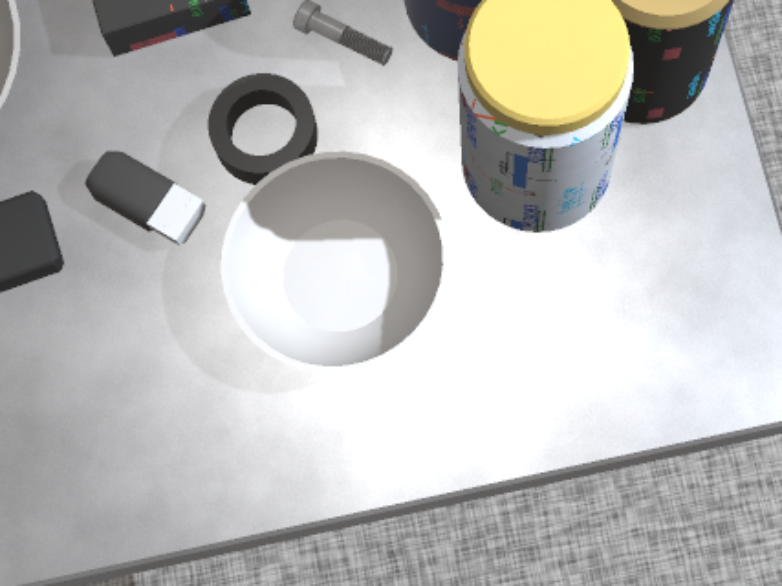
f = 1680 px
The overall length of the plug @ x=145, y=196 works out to 5 centimeters.
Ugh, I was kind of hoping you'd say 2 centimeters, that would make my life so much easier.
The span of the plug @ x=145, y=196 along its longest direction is 5 centimeters.
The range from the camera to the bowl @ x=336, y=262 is 76 centimeters.
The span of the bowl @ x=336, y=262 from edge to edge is 10 centimeters.
